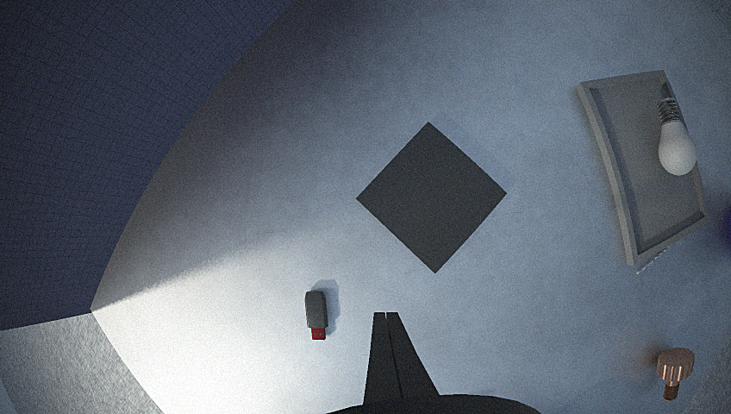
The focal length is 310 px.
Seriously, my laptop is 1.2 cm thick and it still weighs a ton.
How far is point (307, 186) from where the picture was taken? About 27.6 cm
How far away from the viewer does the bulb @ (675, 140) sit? About 18.9 cm
